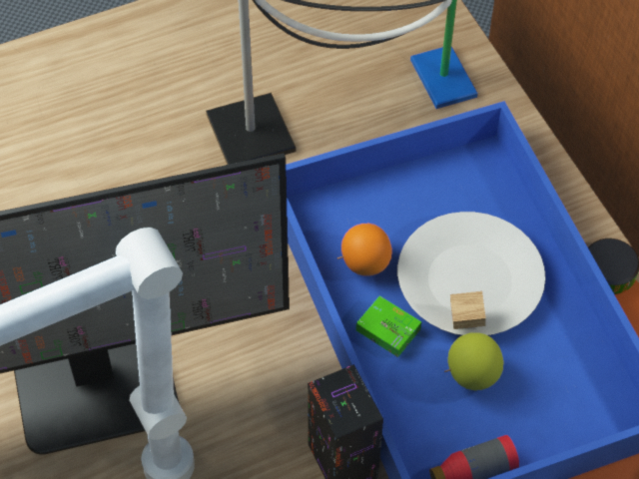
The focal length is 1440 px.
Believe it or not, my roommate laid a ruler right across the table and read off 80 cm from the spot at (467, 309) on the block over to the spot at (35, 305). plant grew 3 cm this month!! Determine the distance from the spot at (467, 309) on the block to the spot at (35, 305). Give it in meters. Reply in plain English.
The distance from the spot at (467, 309) on the block to the spot at (35, 305) is 0.8 meters.
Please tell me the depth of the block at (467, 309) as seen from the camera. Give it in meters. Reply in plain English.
The depth of the block at (467, 309) is 2.3 meters.
